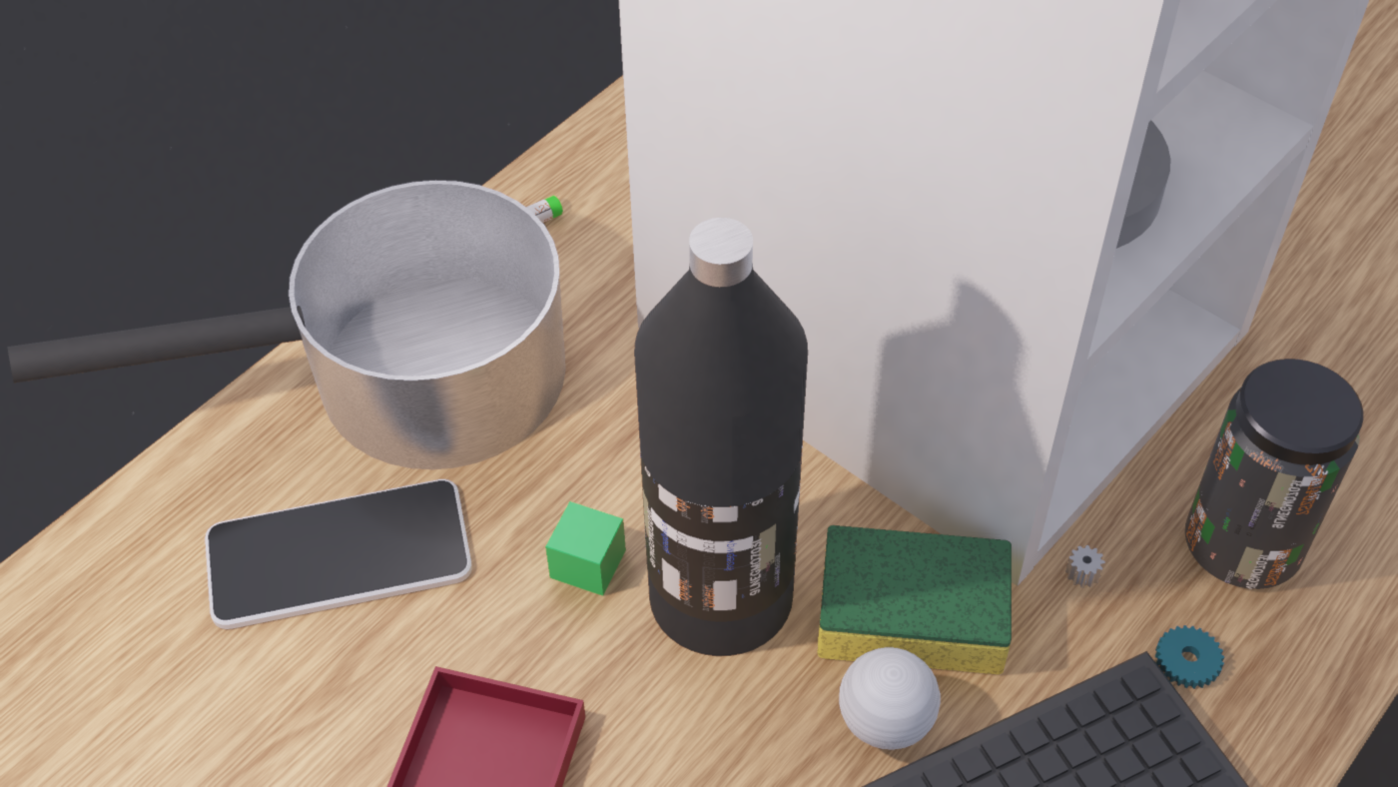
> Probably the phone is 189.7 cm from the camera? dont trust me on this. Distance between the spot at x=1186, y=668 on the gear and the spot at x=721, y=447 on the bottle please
33.8 cm
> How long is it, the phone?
15.8 cm
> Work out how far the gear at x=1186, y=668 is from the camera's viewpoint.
101.5 cm
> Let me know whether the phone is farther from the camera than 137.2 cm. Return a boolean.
false
